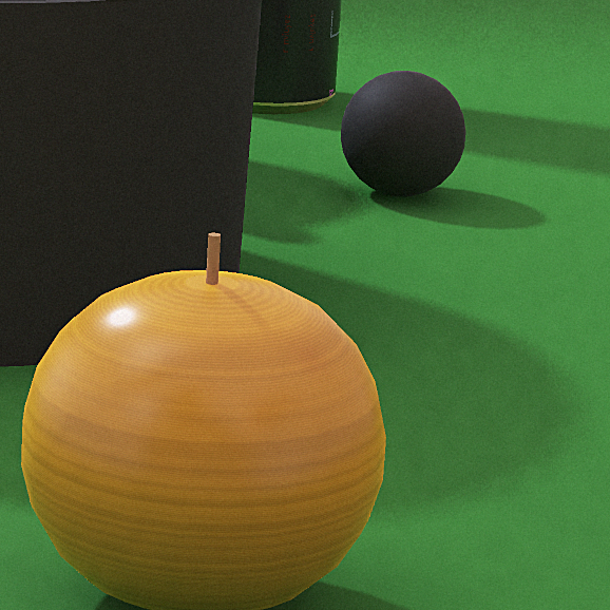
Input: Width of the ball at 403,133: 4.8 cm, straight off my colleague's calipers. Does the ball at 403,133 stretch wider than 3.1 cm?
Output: yes
